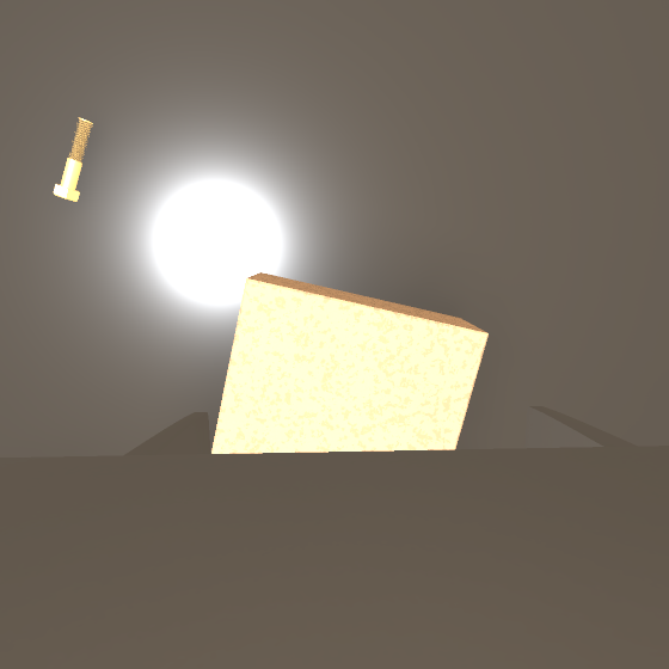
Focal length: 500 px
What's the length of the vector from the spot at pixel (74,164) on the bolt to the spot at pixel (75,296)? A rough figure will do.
6 cm
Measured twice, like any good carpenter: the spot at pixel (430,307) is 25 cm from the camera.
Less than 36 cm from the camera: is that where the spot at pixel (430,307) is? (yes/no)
yes
